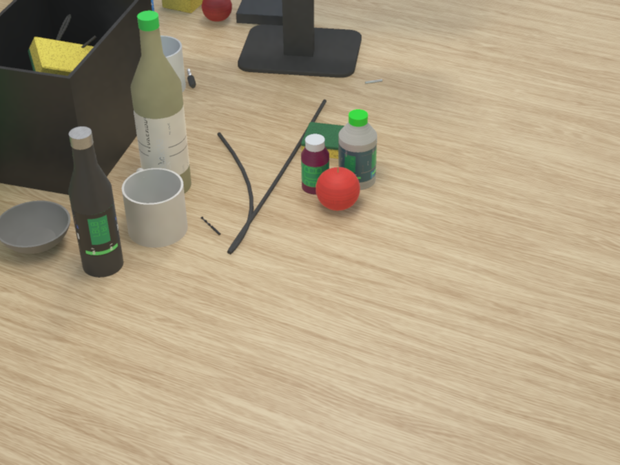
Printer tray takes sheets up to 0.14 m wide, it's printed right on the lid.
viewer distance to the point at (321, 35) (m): 2.1
